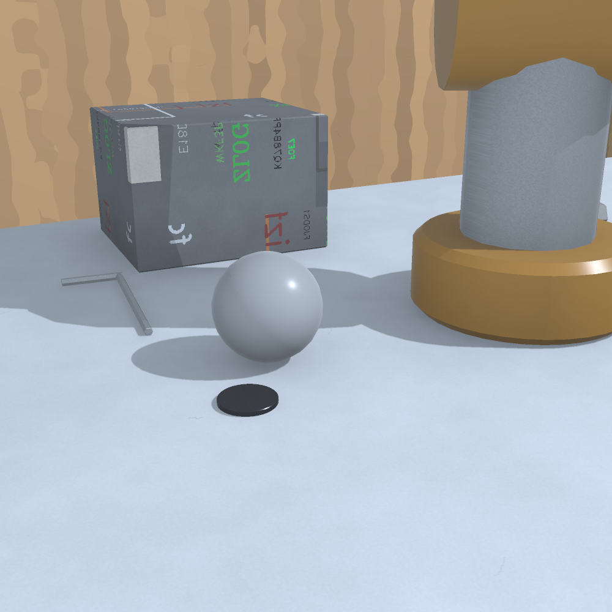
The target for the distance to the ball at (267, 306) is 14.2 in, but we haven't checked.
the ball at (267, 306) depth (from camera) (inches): 11.6
